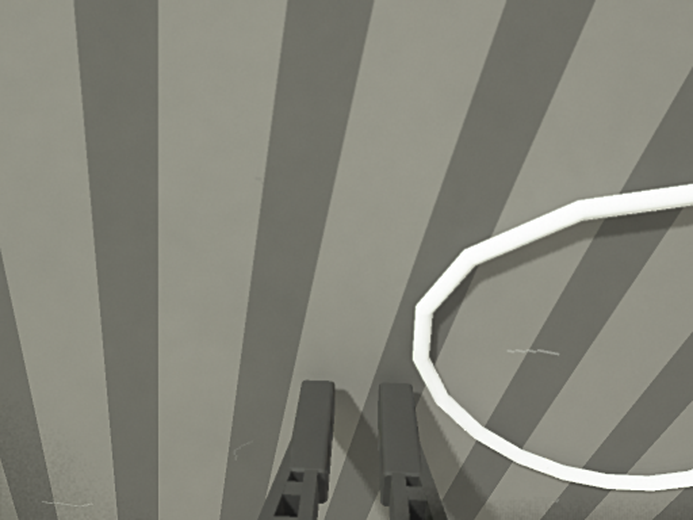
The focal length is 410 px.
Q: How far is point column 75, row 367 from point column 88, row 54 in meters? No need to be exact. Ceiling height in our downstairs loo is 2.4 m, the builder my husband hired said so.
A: 0.08 m
